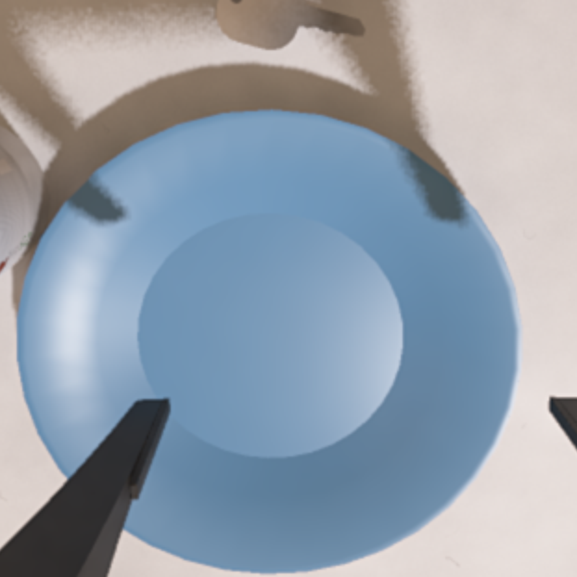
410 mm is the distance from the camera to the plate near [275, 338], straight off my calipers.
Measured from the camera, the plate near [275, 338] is 410 mm away.
